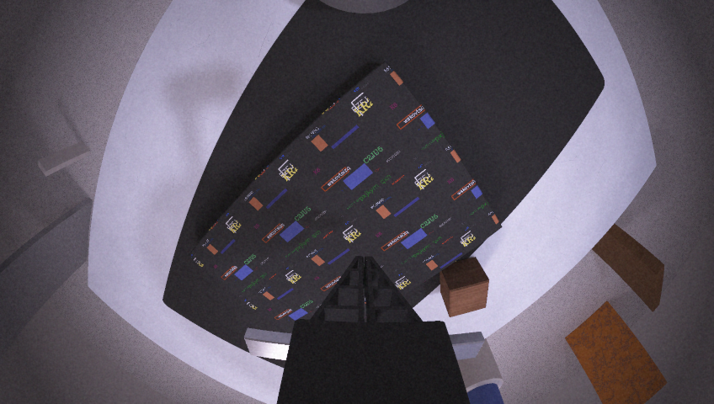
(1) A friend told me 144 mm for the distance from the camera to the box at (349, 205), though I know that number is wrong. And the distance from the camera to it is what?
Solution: 201 mm
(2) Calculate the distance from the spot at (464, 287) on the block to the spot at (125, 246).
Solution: 392 mm
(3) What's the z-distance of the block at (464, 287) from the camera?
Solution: 219 mm
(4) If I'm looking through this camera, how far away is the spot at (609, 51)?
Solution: 157 mm
